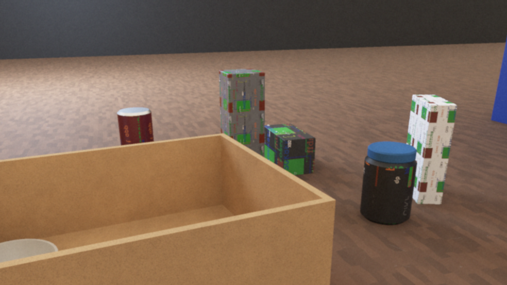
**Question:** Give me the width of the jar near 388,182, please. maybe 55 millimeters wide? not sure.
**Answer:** approximately 71 millimeters

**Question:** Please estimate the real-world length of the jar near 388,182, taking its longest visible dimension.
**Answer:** approximately 122 millimeters

